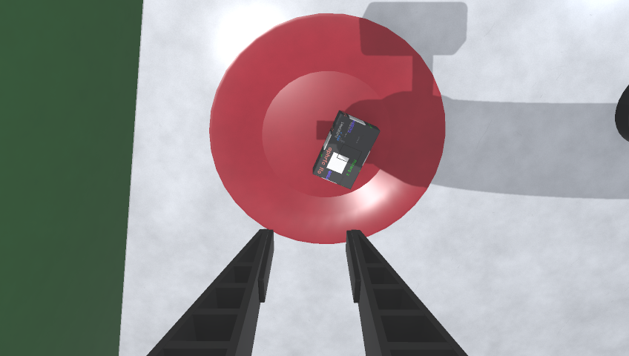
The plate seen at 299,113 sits 37 centimeters from the camera.
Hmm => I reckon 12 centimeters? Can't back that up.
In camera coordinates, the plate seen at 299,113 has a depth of 37 centimeters.
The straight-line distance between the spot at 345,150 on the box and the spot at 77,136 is 71 centimeters.
